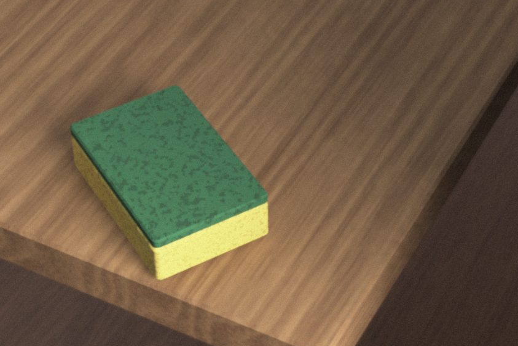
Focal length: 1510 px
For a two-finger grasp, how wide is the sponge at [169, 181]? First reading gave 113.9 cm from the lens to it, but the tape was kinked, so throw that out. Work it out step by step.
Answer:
Depth ≈ 79.0 cm
Edges: (113, 218), (223, 140)
Apparent size = sqrt((223 - 113)^2 + (218 - 140)^2) = 135 px
True size = depth * apparent size / focal length = 79.0 * 135 / 1510 = 7.1 cm
